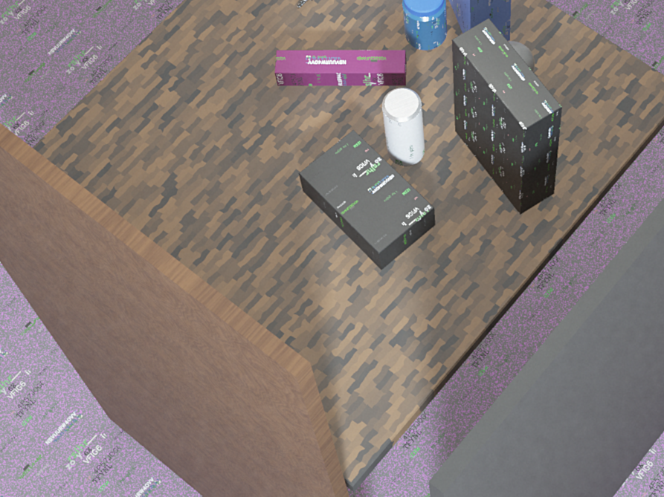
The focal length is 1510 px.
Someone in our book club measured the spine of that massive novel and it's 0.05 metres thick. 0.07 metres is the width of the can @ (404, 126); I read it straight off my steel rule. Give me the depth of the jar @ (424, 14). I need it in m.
It's 2.96 metres away.
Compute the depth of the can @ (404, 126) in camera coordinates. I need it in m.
2.82 metres from the camera.
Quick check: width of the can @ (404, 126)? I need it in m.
0.07 metres
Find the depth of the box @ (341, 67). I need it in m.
3.01 metres.
